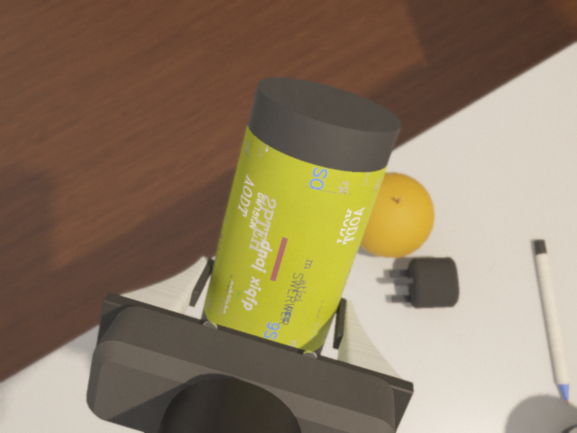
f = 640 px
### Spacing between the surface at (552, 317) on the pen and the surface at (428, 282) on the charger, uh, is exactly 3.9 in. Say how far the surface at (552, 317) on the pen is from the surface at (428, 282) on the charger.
3.9 in.

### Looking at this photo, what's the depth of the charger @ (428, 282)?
17.4 in.

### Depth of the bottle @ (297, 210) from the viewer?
7.6 in.

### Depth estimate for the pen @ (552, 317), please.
18.1 in.

